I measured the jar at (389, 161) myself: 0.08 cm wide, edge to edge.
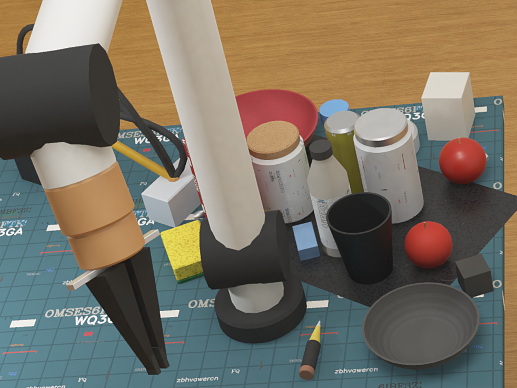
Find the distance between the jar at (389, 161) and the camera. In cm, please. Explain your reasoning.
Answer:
0.08 cm can't be right, so I'll go by the picture.
Real span ≈ 7.9 cm
Endpoints: (360, 171), (416, 160)
Apparent span = sqrt((416 - 360)^2 + (171 - 160)^2) = 57 px
Focal length ≈ 1430 px
Distance from the camera = focal length * real span / apparent span = 1430 * 7.9 / 57 = 198.2 cm
